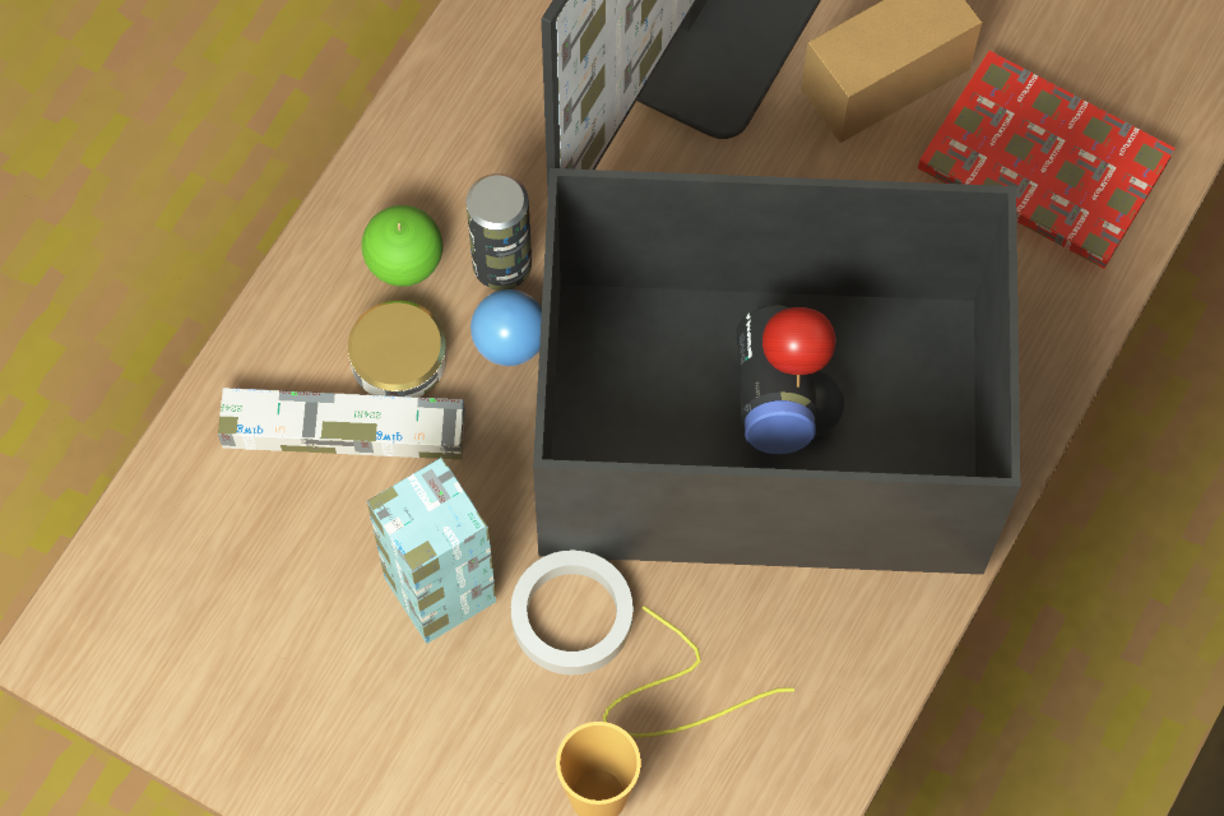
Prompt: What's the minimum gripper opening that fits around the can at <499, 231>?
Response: About 0.05 metres

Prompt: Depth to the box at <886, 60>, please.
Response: About 2.44 metres

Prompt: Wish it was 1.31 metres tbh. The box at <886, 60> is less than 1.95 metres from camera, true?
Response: No

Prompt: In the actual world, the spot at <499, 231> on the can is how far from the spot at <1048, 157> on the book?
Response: About 0.52 metres

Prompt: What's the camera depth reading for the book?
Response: About 2.48 metres

